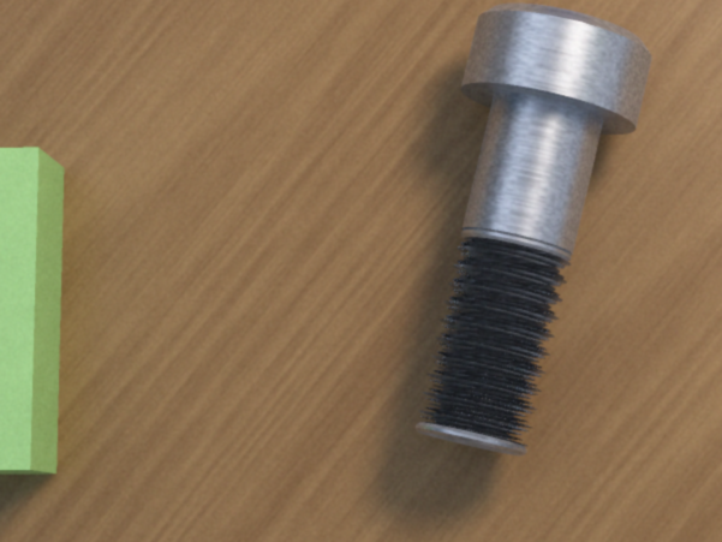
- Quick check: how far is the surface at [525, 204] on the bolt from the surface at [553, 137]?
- 1.2cm or so.
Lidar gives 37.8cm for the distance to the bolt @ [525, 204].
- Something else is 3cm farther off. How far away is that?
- Going by the figure you gave, it's 40.8cm.
